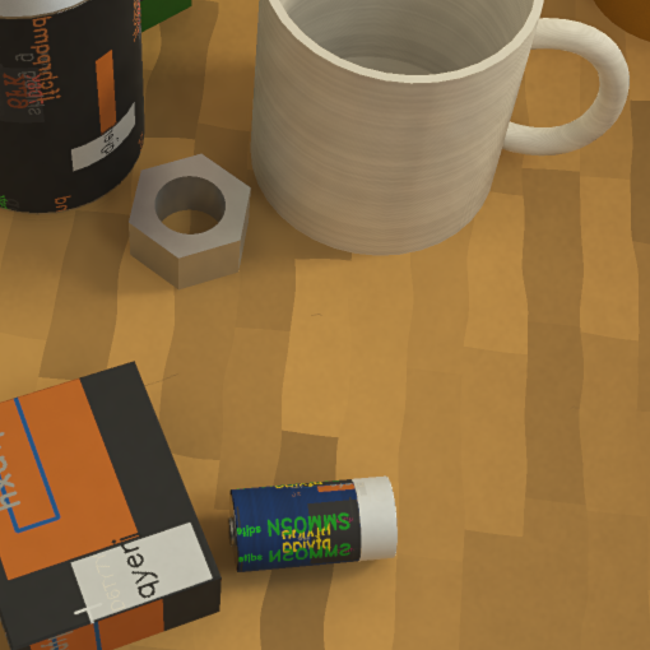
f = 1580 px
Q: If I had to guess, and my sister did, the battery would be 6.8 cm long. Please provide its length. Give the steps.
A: Distance: about 48.5 cm
Edge pixels: (228, 531), (395, 516)
Size in pixels = sqrt((395 - 228)^2 + (531 - 516)^2) = 168 px
Physical size = distance * size in pixels / focal length = 48.5 * 168 / 1580 = 5.2 cm
